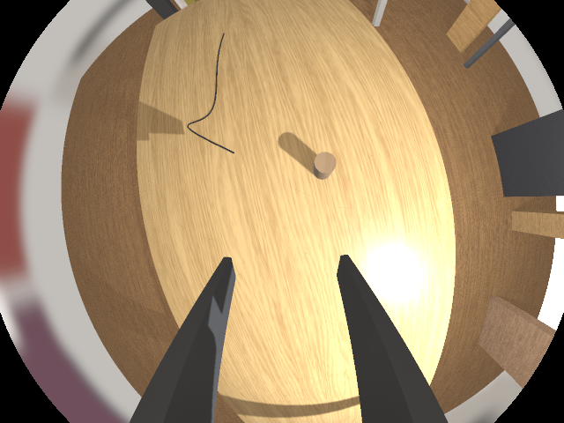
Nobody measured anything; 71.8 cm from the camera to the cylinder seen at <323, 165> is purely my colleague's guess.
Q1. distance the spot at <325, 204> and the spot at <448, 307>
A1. ~42.6 cm

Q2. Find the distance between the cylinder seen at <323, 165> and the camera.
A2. ~25.7 cm

